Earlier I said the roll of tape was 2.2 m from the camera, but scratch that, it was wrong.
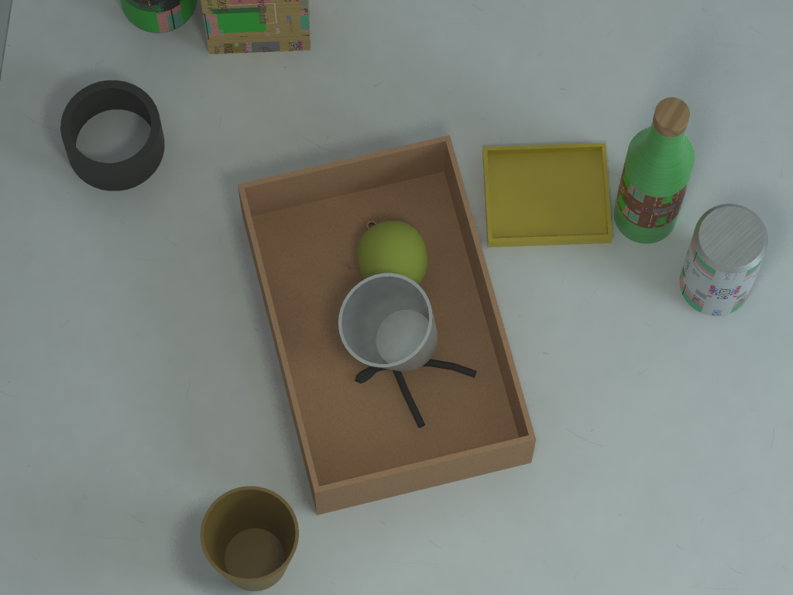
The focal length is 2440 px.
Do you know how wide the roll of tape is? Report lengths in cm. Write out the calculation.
Distance ~ 227.0 cm
Opposite edges: (66, 150), (160, 120)
Span in the image = sqrt((160 - 66)**2 + (150 - 120)**2) = 99 px
True span = distance * span in the image / focal length = 227.0 * 99 / 2440 = 9.2 cm
